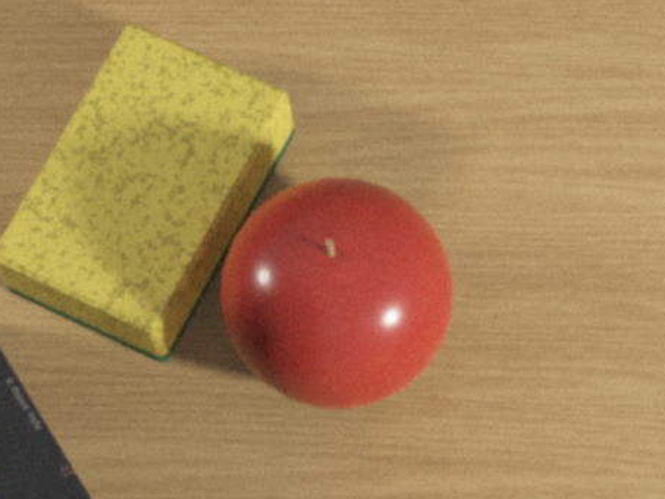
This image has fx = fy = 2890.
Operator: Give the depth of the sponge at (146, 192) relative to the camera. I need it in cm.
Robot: 105.1 centimeters from the camera.
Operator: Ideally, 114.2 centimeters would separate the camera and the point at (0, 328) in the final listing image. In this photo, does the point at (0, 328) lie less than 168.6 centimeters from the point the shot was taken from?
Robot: yes
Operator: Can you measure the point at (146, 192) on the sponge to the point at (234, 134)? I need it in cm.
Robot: That's roughly 3.9 centimeters.
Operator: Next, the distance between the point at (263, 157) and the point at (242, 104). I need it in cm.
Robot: I get 2.1 centimeters.
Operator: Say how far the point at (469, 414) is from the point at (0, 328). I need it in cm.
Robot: Roughly 17.7 centimeters in a straight line.
